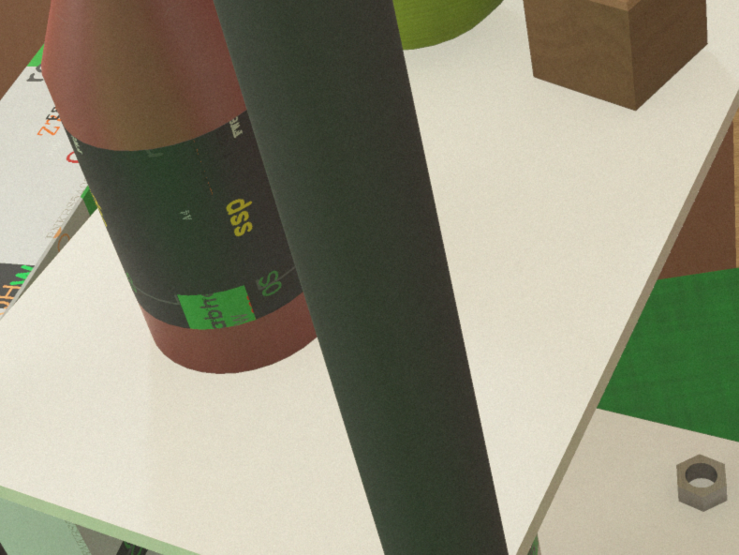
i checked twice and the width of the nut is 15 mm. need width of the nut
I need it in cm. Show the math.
Real size = 1.5 cm (as stated)
No estimate is needed, so the answer is 1.5 cm.
